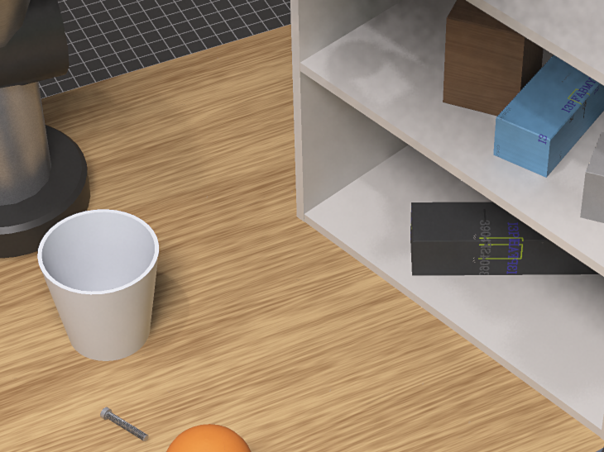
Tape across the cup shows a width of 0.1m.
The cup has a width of 0.1m.
